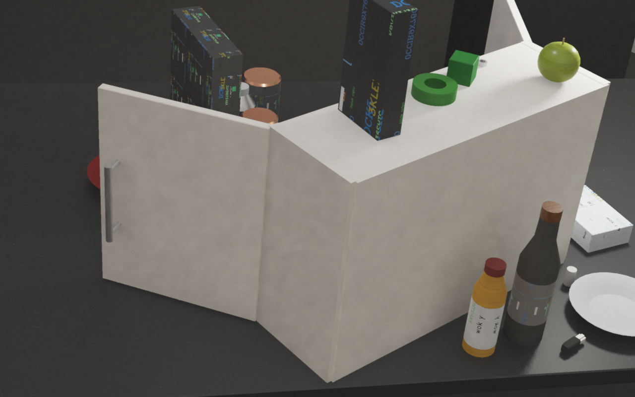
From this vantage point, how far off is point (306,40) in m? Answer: I'd estimate 3.95 meters.
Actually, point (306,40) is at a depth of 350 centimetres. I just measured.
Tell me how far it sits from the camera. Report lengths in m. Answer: I'll go with the given 3.5 meters.
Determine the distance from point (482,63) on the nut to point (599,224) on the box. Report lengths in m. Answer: I get 0.35 meters.
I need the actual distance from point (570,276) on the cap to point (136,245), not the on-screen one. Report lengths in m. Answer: 0.61 meters
